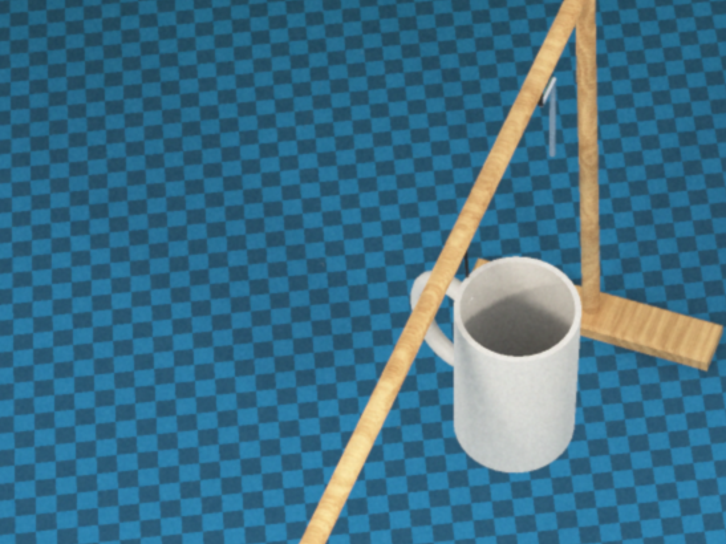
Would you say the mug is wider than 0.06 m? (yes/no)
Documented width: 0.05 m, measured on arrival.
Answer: No
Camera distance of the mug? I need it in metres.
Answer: About 1.12 m
